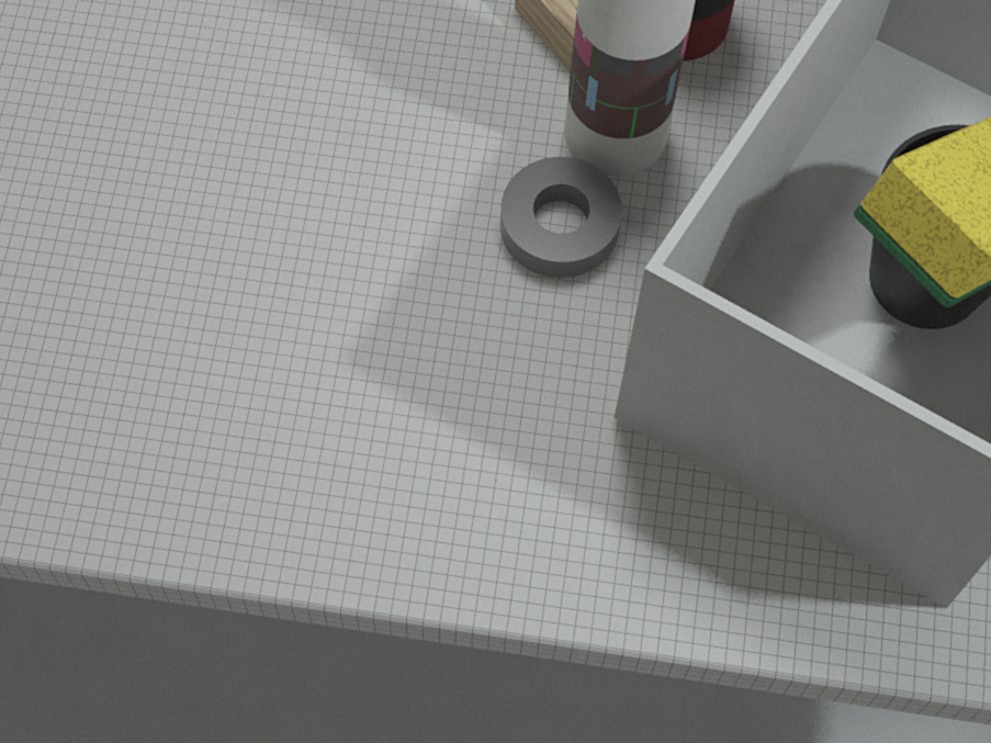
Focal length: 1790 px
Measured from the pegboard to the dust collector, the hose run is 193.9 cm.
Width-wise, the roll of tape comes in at 6.7 cm.
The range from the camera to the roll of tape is 101.6 cm.
